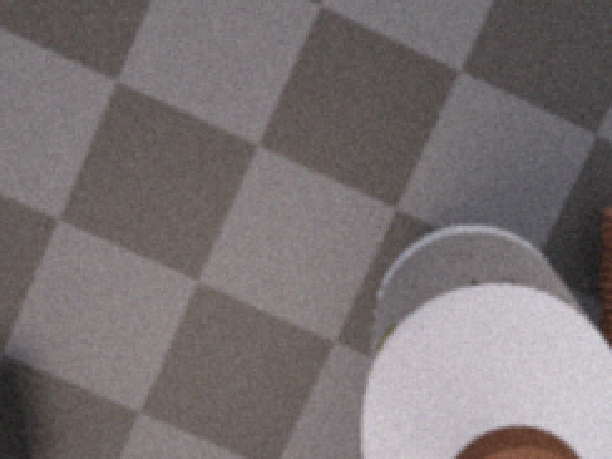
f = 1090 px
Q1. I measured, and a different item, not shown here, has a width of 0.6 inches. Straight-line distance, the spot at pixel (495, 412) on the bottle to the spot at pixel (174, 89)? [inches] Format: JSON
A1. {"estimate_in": 7.2}

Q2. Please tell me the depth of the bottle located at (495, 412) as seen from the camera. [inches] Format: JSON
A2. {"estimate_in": 8.6}

